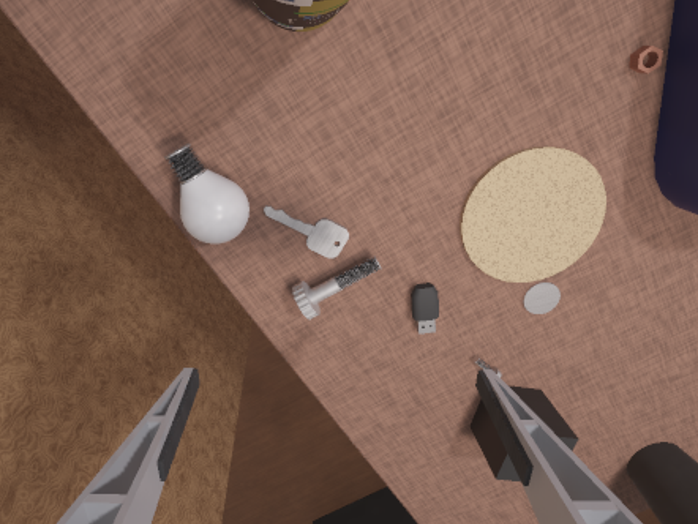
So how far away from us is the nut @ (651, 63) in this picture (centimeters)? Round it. 24
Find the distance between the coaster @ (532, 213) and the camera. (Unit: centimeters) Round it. 27
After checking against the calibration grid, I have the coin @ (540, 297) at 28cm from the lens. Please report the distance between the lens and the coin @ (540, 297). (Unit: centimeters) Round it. 28
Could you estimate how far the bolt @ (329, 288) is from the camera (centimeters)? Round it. 24
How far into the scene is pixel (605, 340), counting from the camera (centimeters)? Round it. 31
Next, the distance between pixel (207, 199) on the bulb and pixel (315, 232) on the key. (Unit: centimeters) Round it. 7
